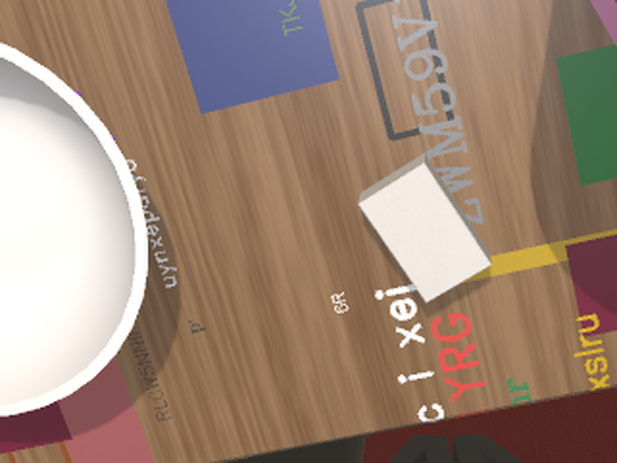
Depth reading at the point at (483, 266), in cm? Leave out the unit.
22.5
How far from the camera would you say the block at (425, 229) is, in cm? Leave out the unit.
22.4
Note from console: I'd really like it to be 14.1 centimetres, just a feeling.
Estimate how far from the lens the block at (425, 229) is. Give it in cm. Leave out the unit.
22.4
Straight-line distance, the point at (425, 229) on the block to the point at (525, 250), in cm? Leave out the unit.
2.9
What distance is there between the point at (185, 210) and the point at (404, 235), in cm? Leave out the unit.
5.8
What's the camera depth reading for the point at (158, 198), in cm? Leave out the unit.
24.1
